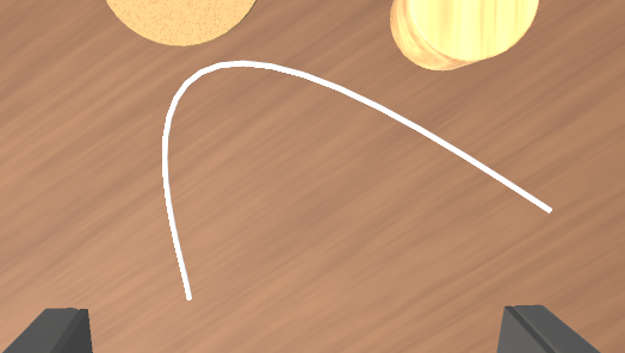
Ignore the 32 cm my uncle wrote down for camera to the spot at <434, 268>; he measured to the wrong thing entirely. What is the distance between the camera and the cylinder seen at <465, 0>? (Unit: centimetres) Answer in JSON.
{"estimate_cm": 20.1}
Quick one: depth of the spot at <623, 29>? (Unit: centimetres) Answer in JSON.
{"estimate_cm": 25}
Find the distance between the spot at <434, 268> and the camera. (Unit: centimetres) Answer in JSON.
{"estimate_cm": 26.5}
